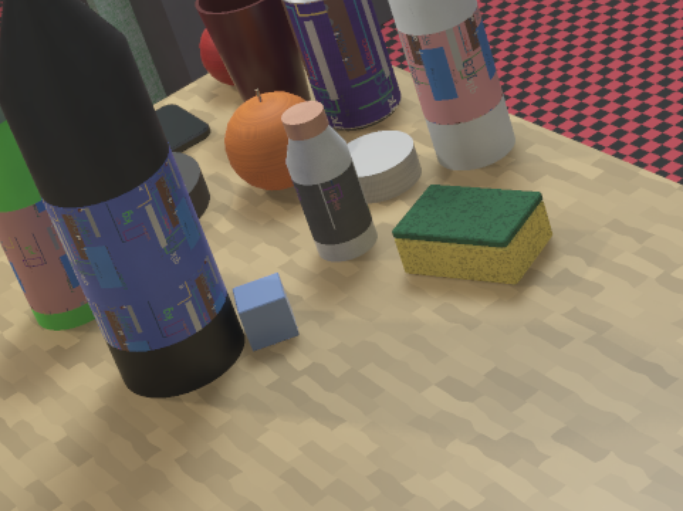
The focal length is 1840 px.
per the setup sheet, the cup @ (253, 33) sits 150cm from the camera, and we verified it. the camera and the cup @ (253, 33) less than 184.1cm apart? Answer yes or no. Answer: Yes
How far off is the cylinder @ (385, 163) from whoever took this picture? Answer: 139.5cm
